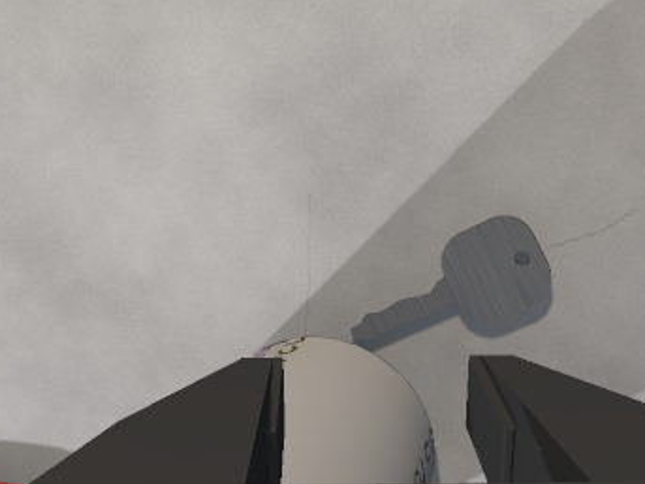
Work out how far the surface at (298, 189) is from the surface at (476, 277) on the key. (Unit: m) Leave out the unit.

0.054

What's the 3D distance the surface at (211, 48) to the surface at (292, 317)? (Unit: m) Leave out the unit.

0.079

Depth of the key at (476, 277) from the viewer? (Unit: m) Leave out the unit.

0.212

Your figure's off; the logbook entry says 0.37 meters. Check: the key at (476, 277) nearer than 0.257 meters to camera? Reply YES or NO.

NO

